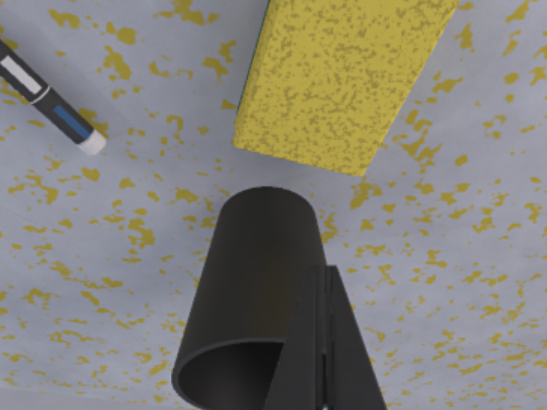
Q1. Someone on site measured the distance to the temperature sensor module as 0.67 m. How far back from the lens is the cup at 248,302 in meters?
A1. 0.218 m.

